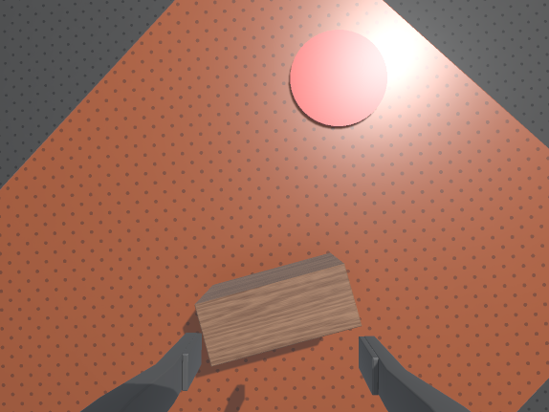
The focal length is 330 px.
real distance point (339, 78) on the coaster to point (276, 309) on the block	23 cm
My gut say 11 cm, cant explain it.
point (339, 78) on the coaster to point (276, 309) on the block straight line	23 cm
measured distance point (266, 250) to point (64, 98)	122 cm
